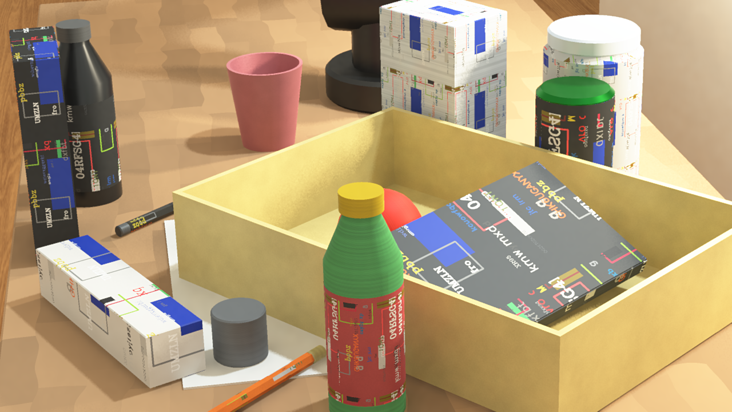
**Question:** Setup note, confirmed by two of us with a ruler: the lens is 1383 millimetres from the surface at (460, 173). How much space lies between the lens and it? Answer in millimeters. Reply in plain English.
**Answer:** That's 1383 millimetres.

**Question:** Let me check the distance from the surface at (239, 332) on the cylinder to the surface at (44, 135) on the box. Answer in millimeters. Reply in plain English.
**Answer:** I get 266 millimetres.

